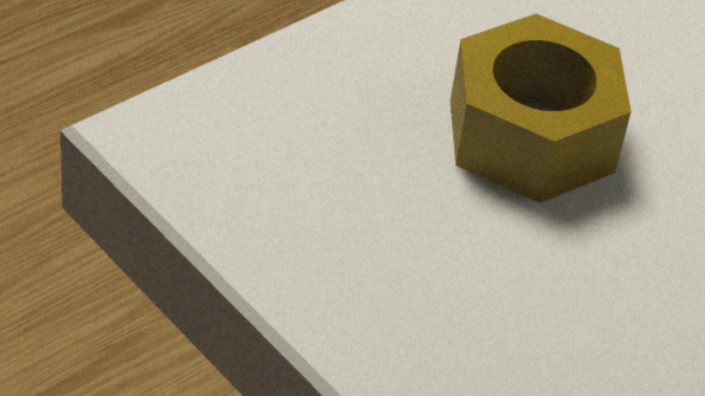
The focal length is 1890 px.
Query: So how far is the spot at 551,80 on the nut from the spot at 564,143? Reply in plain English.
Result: Close to 1.3 inches.
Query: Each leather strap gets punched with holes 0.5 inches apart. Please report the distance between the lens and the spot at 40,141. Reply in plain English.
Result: It's roughly 54.8 inches from the lens.
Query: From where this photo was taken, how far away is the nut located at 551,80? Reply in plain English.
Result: The nut located at 551,80 sits about 18 inches away.
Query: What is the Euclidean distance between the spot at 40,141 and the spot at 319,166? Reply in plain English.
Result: I'd say 38.4 inches.
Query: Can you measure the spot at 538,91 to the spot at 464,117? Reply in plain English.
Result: About 1.3 inches apart.
